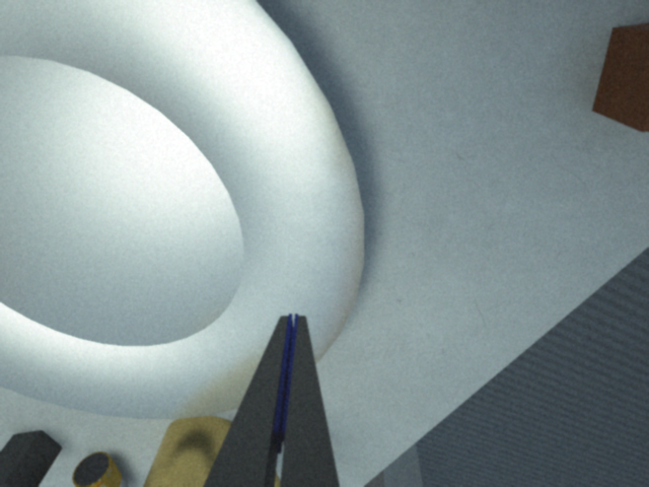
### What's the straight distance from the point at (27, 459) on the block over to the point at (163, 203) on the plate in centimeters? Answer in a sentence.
In the real scene, the point at (27, 459) on the block and the point at (163, 203) on the plate are separated by 23.9 cm, point to point.

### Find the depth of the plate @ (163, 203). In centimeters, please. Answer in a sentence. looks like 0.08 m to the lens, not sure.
The z-distance from the camera to the plate @ (163, 203) is 16.1 cm.

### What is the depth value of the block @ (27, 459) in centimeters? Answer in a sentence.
Measured from the camera, the block @ (27, 459) is 25.9 cm away.

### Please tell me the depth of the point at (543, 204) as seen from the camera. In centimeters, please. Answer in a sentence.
The camera sees the point at (543, 204) at a depth of 15.9 cm.

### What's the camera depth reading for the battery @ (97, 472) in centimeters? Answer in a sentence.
The camera sees the battery @ (97, 472) at a depth of 27.4 cm.

